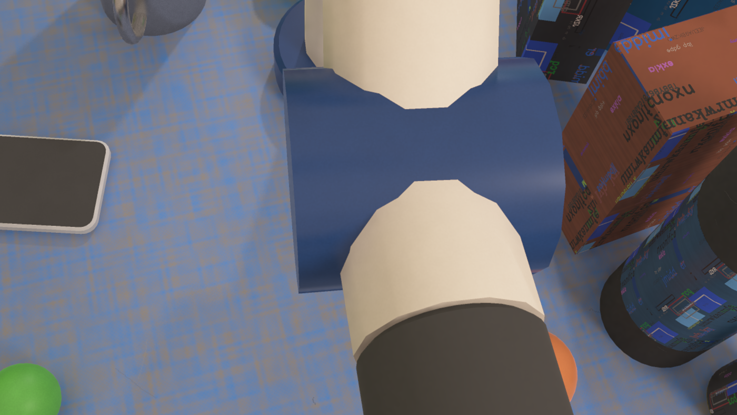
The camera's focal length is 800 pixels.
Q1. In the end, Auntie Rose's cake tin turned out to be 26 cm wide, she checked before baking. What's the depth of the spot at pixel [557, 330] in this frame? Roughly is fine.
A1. 53 cm

